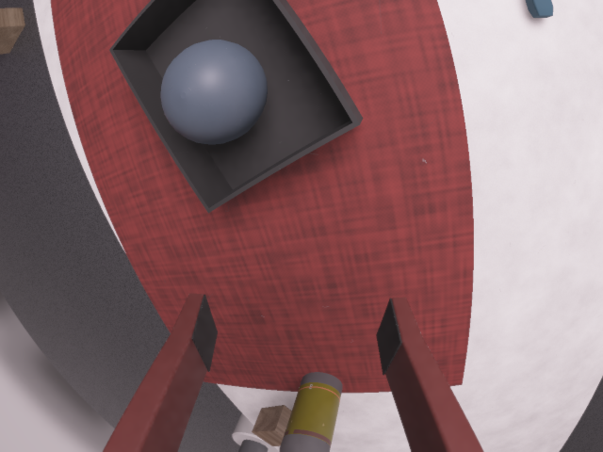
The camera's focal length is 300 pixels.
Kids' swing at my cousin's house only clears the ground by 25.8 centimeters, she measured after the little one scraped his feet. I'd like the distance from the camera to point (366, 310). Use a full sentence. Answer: Measured from the camera, point (366, 310) is 26.2 centimeters away.
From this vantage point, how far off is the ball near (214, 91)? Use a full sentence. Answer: In camera coordinates, the ball near (214, 91) has a depth of 14.2 centimeters.
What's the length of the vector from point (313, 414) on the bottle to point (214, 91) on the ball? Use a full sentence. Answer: The 3D distance between point (313, 414) on the bottle and point (214, 91) on the ball comes to 29.4 centimeters.
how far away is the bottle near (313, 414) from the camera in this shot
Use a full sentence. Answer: The z-distance from the camera to the bottle near (313, 414) is 26.5 centimeters.
